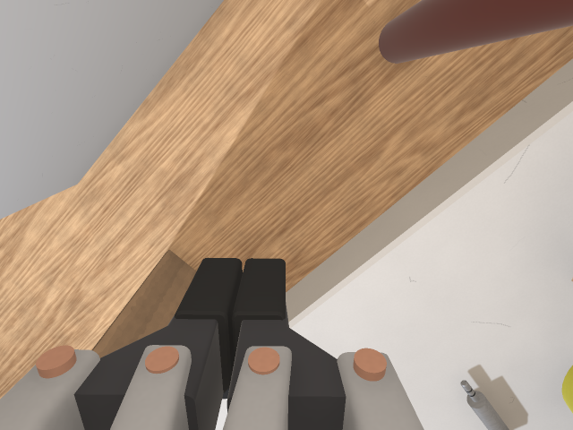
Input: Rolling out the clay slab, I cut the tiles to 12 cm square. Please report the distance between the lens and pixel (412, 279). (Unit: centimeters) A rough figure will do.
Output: It's about 14 cm away.
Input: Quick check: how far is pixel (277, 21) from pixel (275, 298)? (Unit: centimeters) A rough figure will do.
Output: Looks like 77 cm.
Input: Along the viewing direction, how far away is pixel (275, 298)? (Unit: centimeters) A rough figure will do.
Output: 6 cm from the camera.
